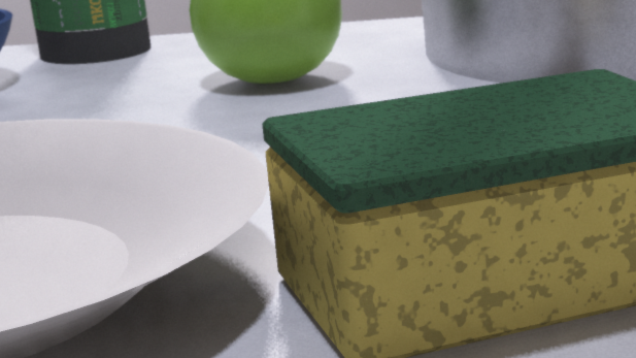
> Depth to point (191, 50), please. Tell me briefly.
Point (191, 50) is at a depth of 0.584 m.
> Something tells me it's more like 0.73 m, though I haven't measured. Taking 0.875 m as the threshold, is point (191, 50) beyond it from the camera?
No.
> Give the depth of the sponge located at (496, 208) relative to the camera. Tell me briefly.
The z-distance from the camera to the sponge located at (496, 208) is 0.245 m.
